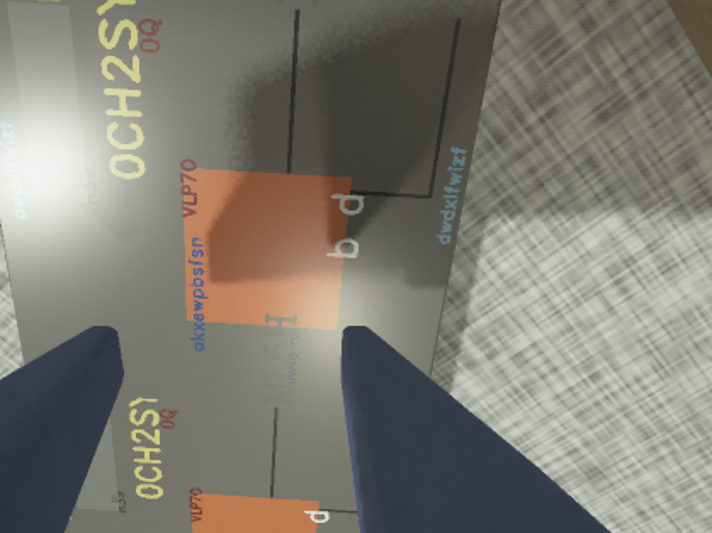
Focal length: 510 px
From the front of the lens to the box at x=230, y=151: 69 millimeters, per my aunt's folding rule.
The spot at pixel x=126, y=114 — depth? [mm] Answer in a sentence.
The depth is 65 millimeters.
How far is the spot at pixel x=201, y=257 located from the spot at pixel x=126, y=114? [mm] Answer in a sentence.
I get 23 millimeters.
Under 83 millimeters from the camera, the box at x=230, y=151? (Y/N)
Y
